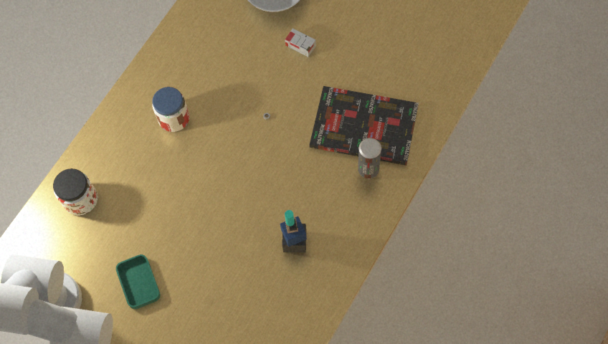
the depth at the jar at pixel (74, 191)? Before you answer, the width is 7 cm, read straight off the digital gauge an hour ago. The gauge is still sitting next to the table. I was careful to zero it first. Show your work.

True size: about 7.0 cm, as given
Endpoints: (60, 201), (90, 181)
Size in the image = sqrt((90 - 60)^2 + (201 - 181)^2) = 36 px
Focal length: about 950 px
Distance from the camera = focal length * true size / size in the image = 950 * 7.0 / 36 = 184.7 cm
